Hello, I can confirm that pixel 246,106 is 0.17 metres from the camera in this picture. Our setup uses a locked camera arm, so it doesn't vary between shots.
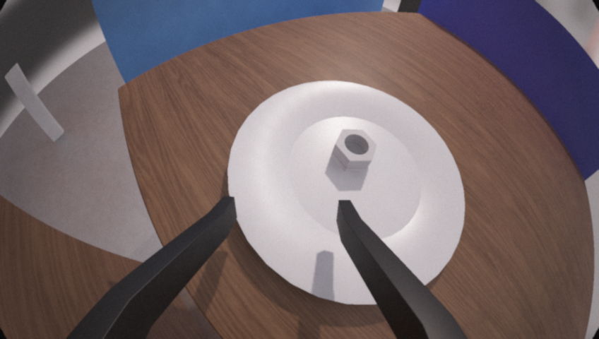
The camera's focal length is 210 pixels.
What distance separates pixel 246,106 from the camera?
0.17 metres

